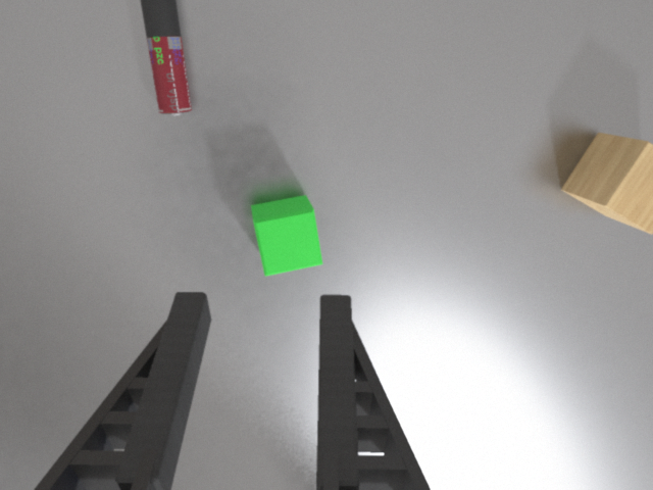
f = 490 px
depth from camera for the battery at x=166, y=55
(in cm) 20.6 centimeters.
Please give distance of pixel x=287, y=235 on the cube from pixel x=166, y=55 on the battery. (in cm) 9.2 centimeters.
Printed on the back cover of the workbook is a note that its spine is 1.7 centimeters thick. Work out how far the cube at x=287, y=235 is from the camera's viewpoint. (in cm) 22.7 centimeters.
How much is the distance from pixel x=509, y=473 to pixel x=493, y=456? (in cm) 2.2 centimeters.
